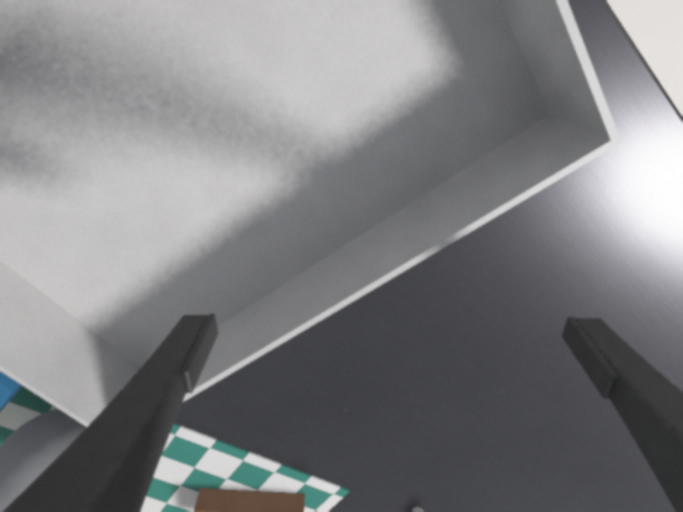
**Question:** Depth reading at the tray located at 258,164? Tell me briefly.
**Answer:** I'd estimate 15 centimeters.

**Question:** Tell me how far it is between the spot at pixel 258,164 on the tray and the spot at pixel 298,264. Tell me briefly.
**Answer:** It's about 4.3 centimeters.

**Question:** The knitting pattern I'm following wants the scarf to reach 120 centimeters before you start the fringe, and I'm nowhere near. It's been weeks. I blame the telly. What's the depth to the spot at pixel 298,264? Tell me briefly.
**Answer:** That's 17 centimeters.

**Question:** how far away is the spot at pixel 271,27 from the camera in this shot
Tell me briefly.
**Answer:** The depth is 12.9 centimeters.

